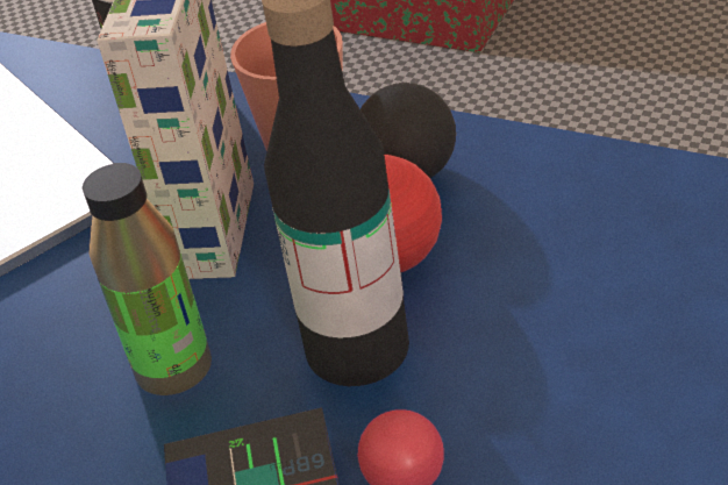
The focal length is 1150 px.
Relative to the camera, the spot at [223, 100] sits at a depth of 28 in.
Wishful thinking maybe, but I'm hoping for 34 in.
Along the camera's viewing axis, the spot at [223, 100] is 28 in out.
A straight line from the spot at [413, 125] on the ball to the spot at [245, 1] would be 66 in long.
